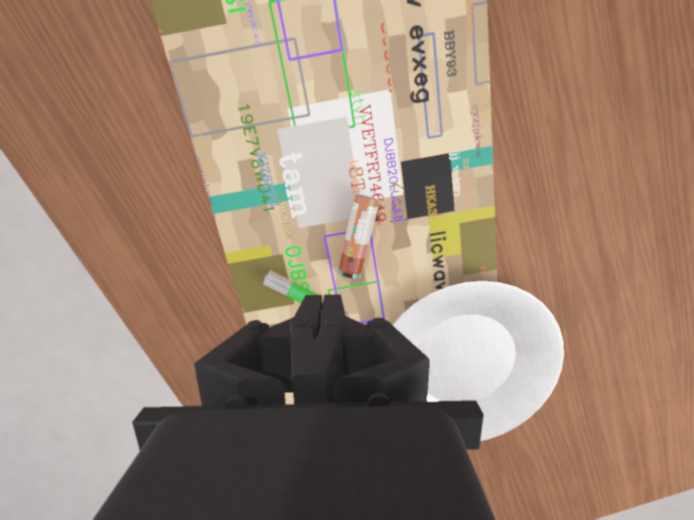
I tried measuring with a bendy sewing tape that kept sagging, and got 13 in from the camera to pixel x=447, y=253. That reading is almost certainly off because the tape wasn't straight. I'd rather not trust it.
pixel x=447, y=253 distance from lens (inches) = 12
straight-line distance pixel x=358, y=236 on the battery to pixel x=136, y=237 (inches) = 7.7
